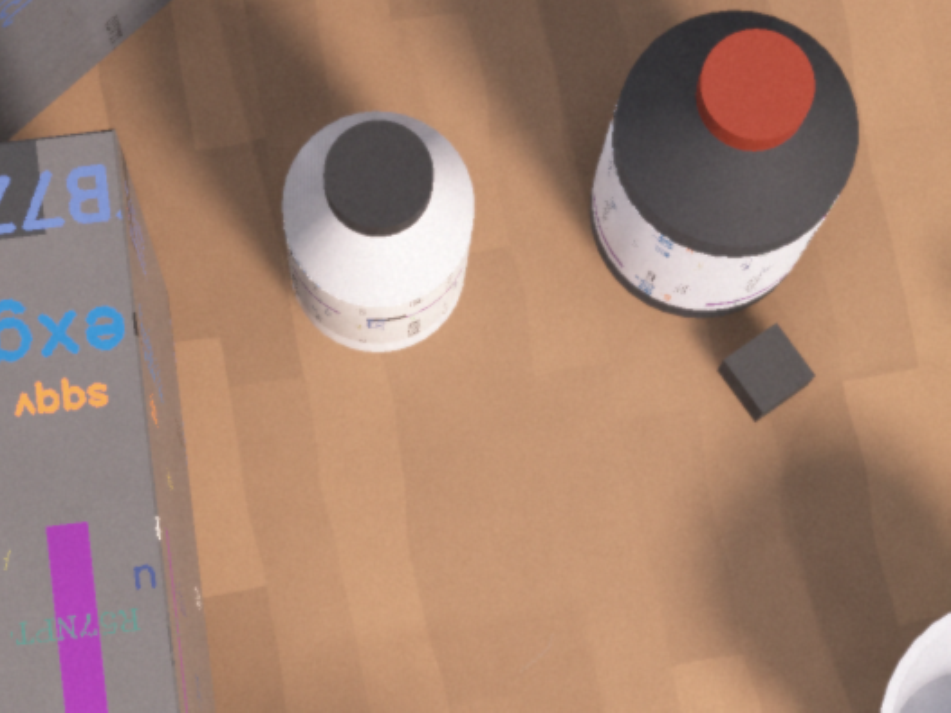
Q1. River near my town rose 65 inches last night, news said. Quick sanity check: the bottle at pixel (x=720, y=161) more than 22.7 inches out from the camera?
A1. Yes

